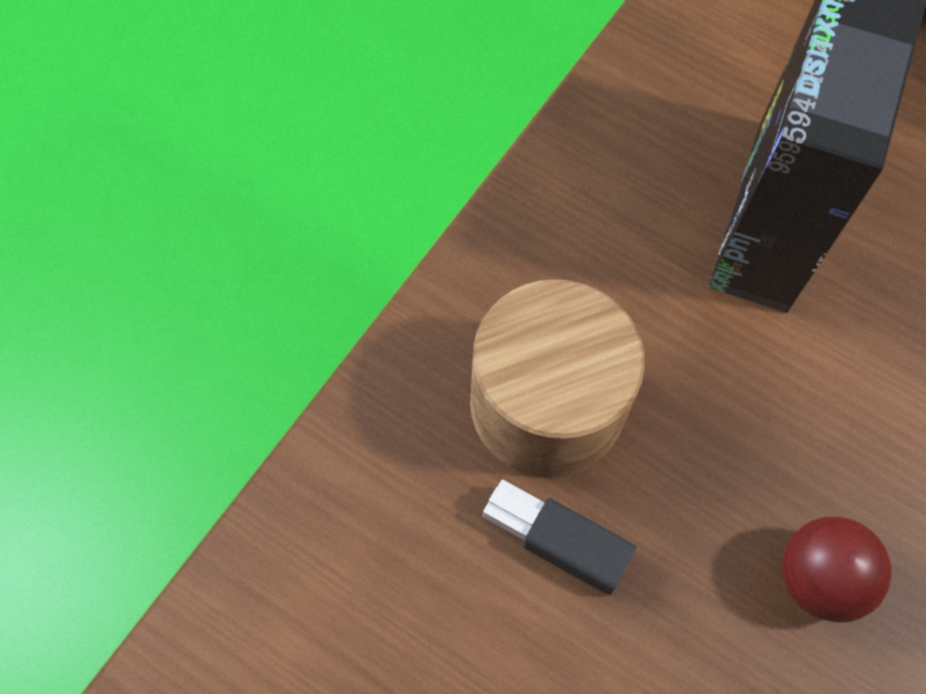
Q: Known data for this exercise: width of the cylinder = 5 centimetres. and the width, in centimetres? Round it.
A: 5 centimetres
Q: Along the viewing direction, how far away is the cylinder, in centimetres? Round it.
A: approximately 33 centimetres
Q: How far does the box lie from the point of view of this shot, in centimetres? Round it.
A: approximately 31 centimetres
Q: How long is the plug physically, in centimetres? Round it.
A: approximately 5 centimetres
